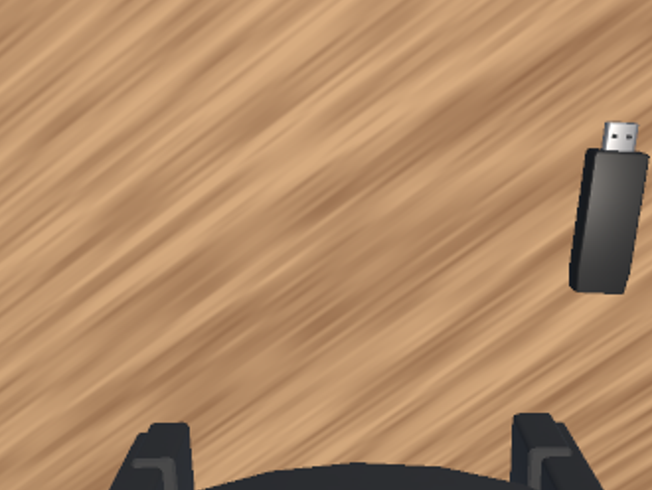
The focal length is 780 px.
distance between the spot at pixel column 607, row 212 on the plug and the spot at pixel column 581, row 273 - 1.7 centimetres
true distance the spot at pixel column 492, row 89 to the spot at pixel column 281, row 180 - 5.7 centimetres
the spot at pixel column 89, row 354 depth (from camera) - 20.8 centimetres
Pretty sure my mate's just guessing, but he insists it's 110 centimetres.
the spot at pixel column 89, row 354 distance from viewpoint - 20.8 centimetres
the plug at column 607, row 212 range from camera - 19.2 centimetres
